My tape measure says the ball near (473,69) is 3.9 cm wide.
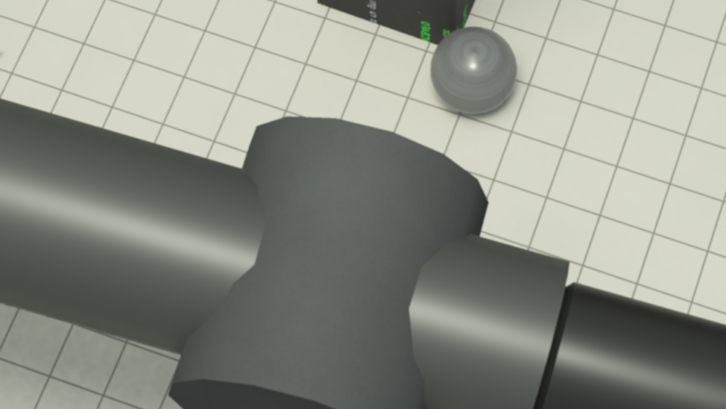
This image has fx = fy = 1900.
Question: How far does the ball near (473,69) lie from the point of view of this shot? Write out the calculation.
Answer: True size ≈ 3.9 cm (as stated)
Opposite edges: (430, 70), (516, 70)
Apparent size = 516 - 430 = 86 px
Depth = focal length · true size / apparent size = 1900 · 3.9 / 86 = 86.2 cm
